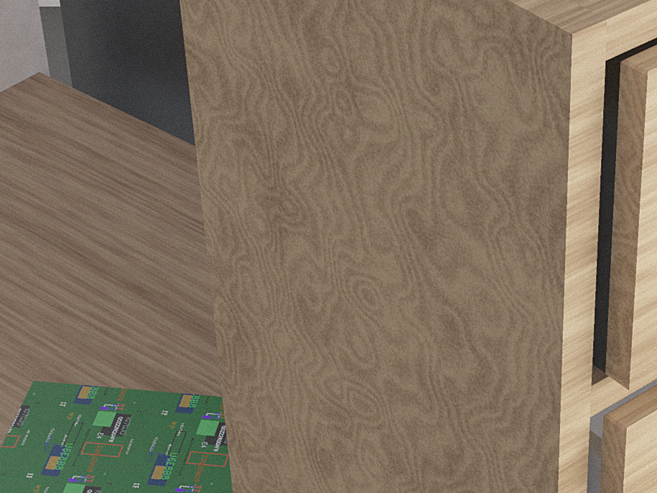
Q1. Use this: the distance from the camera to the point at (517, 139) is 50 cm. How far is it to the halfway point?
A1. 25 cm

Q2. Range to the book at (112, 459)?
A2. About 107.1 cm

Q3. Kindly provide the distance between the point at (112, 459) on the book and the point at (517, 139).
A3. About 61.7 cm

